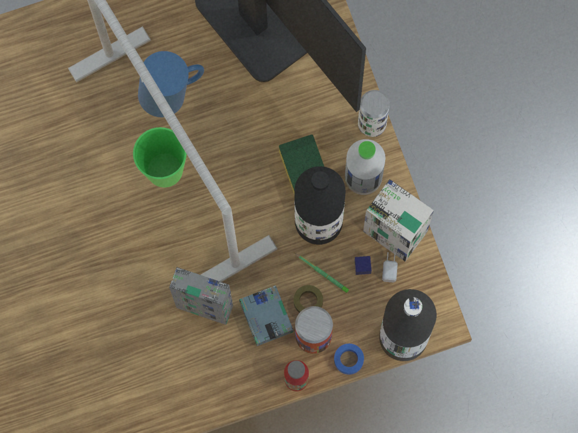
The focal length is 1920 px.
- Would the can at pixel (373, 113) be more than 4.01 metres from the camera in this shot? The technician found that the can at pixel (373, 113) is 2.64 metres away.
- no
